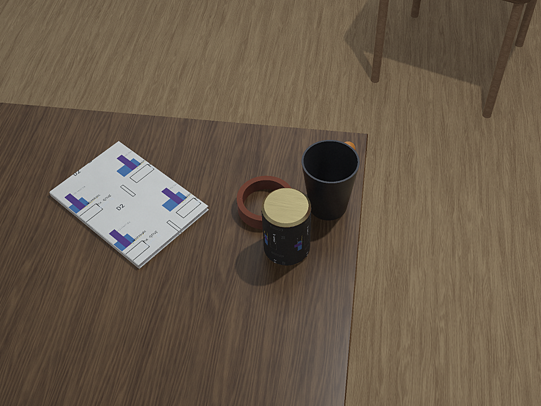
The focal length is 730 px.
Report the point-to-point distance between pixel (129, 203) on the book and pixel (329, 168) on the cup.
0.339 m
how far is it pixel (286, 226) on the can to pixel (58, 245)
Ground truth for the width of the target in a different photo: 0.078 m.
0.387 m
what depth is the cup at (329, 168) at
1.193 m
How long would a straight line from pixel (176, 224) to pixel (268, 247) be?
0.168 m
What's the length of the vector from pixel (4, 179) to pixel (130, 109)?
1.126 m
